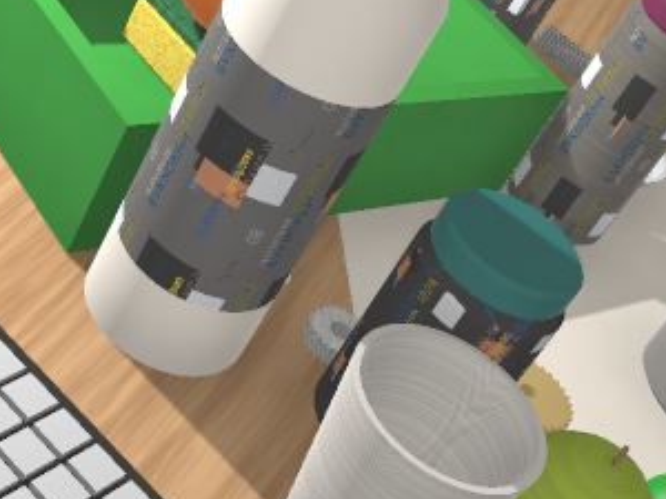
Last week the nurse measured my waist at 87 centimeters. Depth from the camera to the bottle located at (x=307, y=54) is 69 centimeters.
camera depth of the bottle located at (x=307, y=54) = 69 centimeters
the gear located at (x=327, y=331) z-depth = 89.1 centimeters
